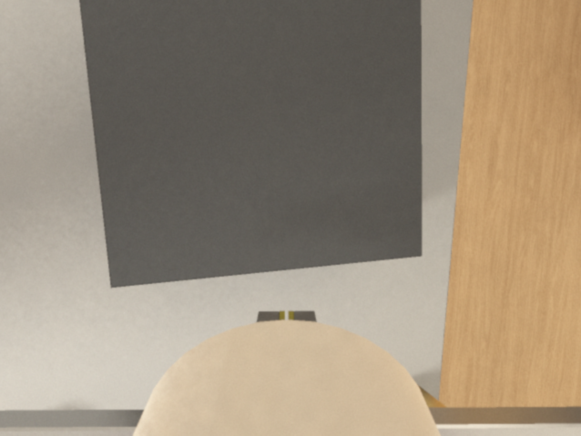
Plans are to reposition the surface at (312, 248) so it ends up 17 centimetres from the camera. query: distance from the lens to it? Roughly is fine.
About 19 centimetres.
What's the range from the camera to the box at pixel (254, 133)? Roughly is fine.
About 18 centimetres.
